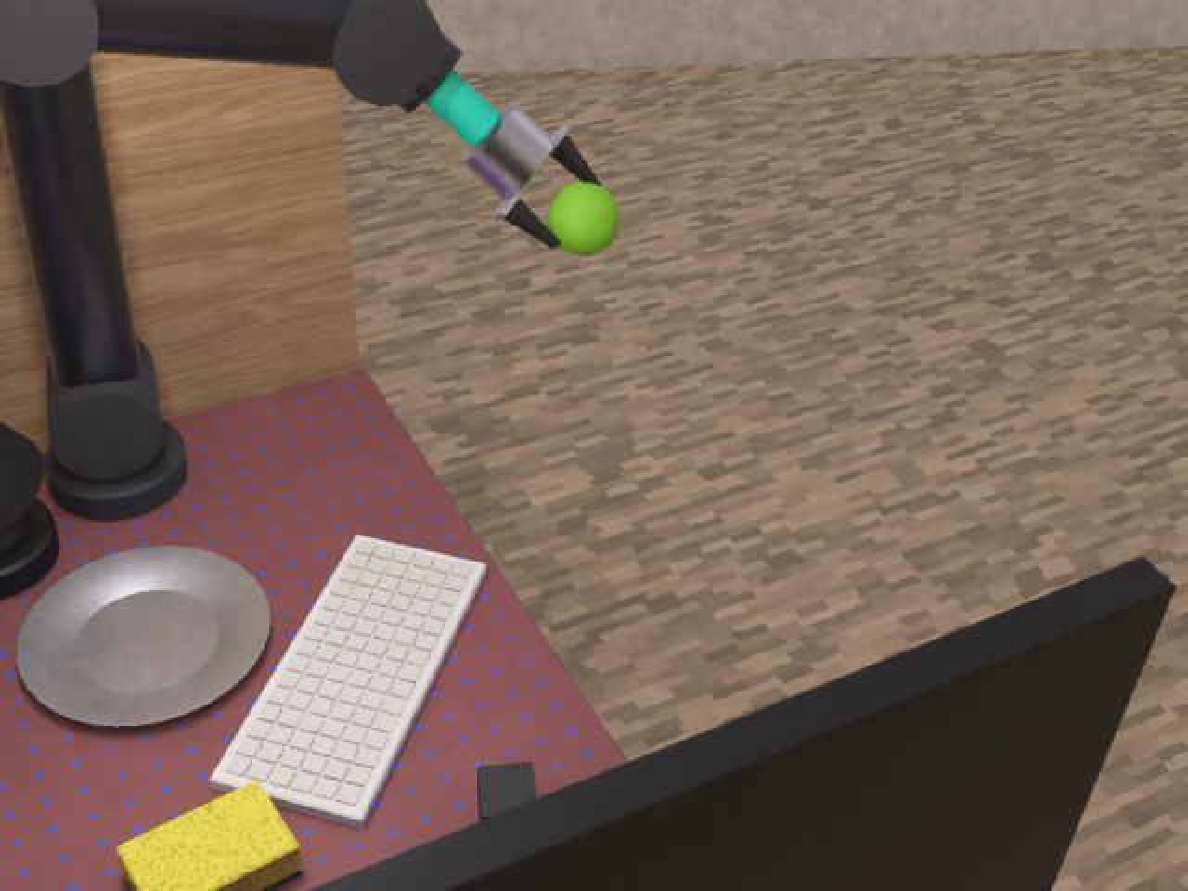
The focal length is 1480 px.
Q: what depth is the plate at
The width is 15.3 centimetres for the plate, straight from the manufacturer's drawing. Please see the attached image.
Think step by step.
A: Physical size ≈ 15.3 cm (from the question)
Opposite edges: (18, 656), (269, 615)
Size in pixels = √((269 - 18)² + (656 - 615)²) = 254 px
Depth = focal length × physical size / size in pixels = 1480 × 15.3 / 254 = 89.1 cm
